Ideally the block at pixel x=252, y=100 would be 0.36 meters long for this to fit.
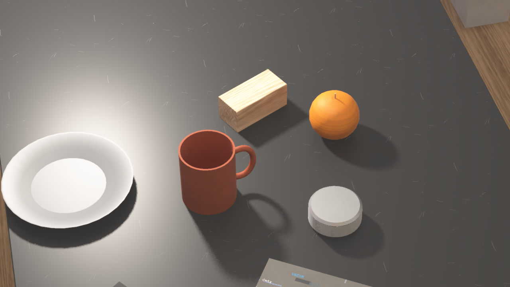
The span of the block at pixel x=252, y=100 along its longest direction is 0.12 meters.
